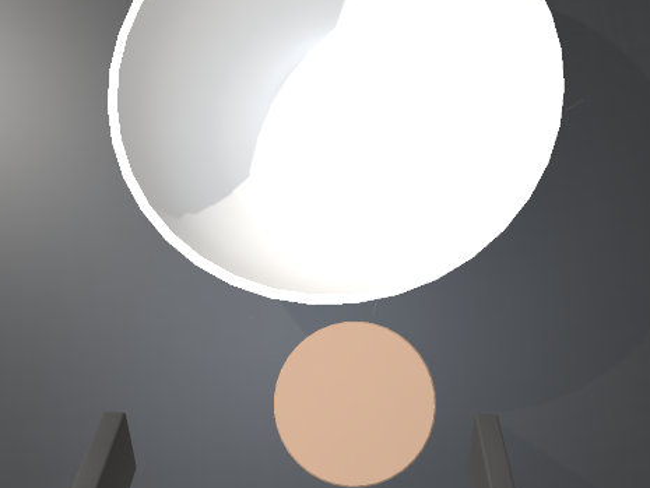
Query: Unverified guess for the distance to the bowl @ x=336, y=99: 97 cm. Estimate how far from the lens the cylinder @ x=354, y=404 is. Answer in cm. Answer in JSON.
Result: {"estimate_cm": 18}
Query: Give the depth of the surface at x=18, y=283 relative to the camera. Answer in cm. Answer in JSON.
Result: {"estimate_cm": 28}
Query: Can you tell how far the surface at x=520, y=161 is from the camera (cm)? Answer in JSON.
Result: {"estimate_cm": 23}
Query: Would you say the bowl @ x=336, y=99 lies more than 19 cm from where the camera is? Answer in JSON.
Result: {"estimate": true}
